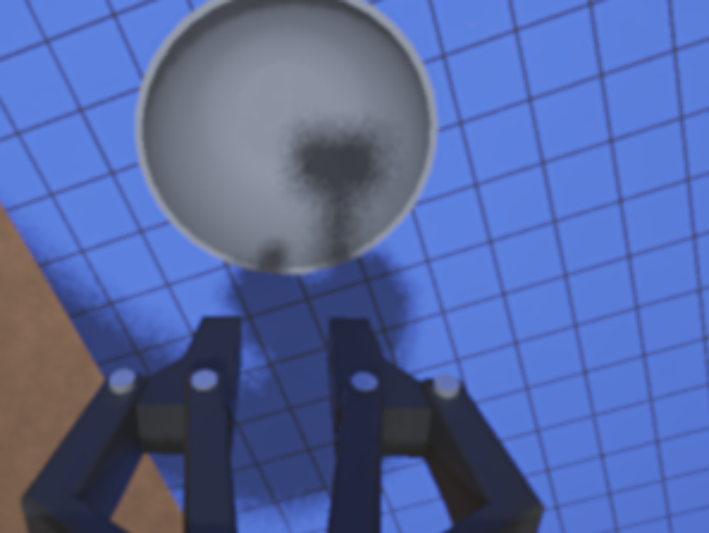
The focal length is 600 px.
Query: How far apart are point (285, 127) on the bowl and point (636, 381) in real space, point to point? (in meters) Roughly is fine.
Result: Just about 0.26 m.
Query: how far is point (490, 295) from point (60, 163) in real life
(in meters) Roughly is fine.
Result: That's roughly 0.24 m.
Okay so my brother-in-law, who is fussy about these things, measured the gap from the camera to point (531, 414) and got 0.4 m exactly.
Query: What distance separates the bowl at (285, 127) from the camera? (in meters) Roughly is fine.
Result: 0.29 m.
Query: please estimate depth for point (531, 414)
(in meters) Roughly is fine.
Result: Using the given value, 0.4 m.
